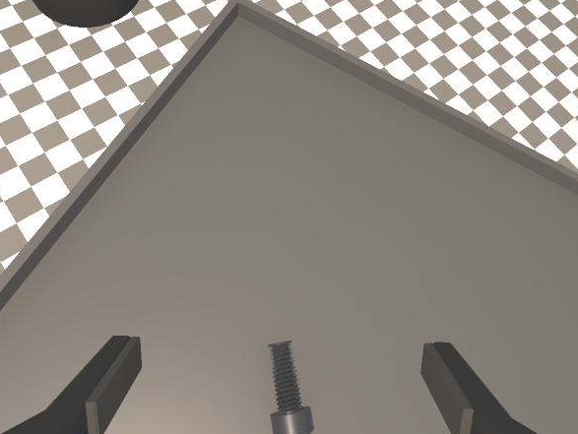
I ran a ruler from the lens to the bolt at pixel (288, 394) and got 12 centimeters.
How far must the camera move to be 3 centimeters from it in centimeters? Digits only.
9
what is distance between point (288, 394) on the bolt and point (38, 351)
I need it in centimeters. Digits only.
7.6
